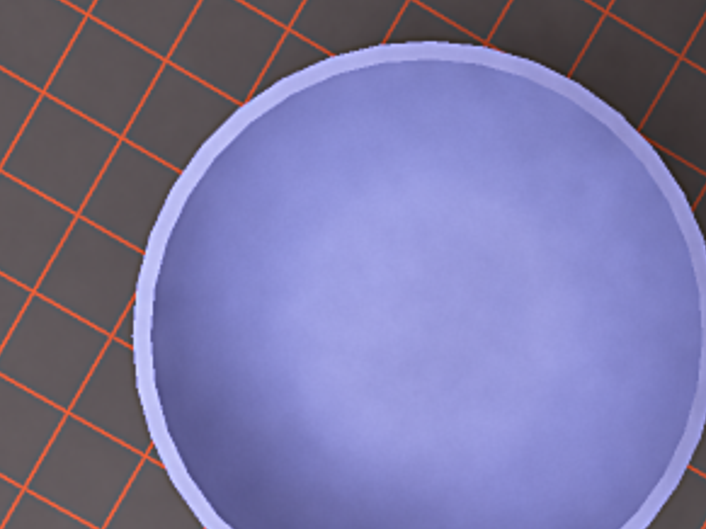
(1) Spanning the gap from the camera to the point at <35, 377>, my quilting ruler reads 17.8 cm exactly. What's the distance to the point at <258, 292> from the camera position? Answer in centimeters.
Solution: It's 16.6 cm away.
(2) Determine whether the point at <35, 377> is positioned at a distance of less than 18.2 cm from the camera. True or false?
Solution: True.
